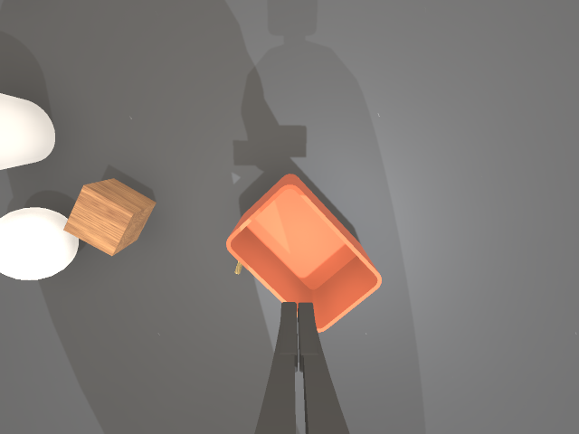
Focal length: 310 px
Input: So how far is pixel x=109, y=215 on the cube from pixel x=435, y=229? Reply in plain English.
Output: 26.2 cm or so.
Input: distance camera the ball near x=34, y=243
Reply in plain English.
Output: The ball near x=34, y=243 sits about 22.1 cm away.
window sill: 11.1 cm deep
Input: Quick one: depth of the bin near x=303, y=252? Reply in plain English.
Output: 27 cm, roughly.
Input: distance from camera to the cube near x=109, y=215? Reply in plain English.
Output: The cube near x=109, y=215 sits about 22.6 cm away.
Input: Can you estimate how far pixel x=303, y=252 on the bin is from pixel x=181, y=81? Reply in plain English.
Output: ~17 cm
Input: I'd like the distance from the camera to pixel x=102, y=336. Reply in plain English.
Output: It's 29.7 cm away.
